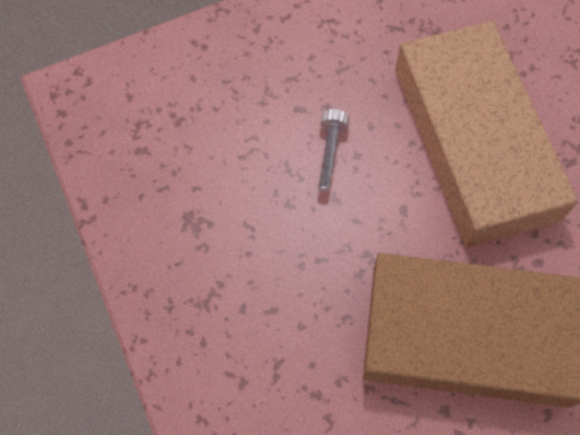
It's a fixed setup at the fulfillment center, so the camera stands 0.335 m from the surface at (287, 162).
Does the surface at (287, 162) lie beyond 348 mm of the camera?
No

